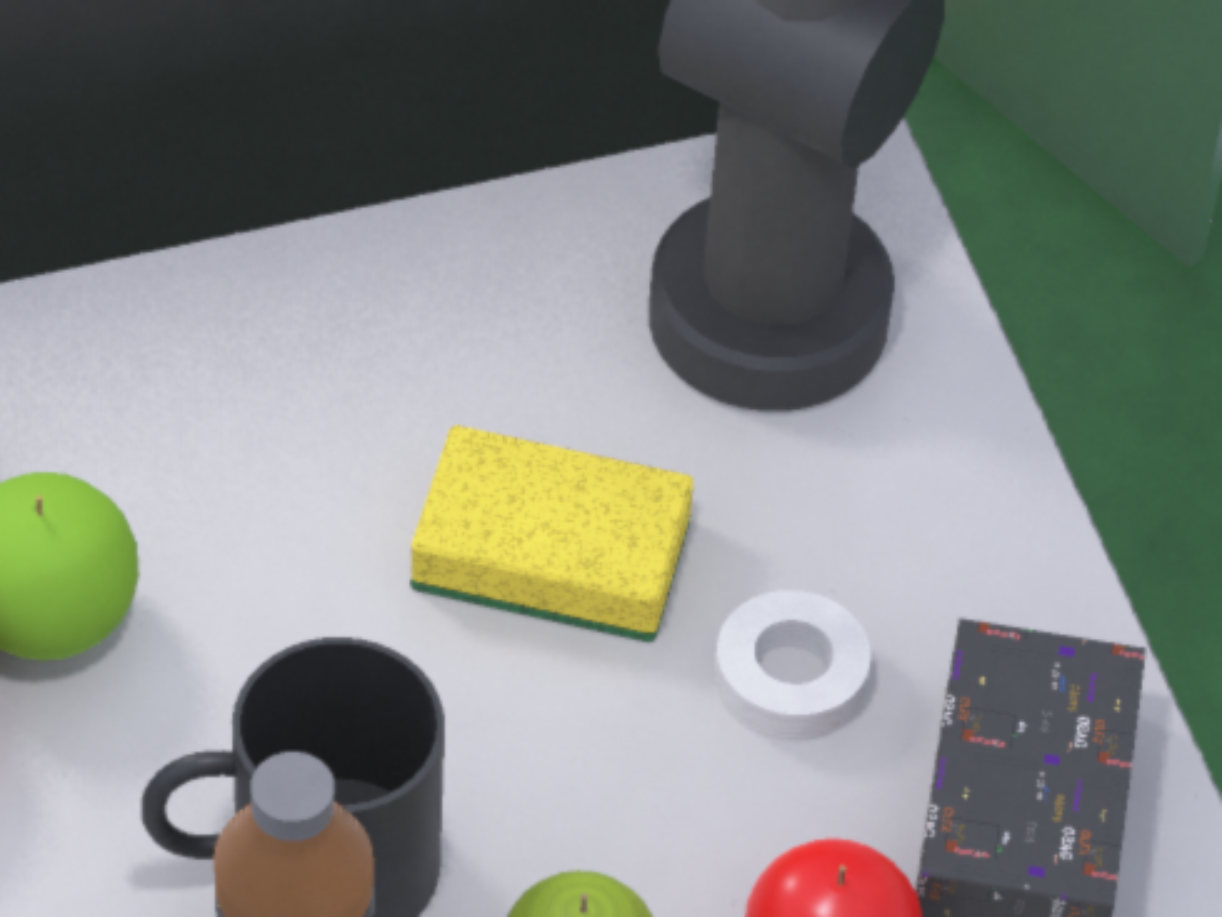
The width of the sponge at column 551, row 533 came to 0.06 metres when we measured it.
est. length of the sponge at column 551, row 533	0.09 metres
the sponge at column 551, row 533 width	0.06 metres
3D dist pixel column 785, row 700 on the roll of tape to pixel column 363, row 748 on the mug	0.14 metres
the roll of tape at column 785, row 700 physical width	0.05 metres
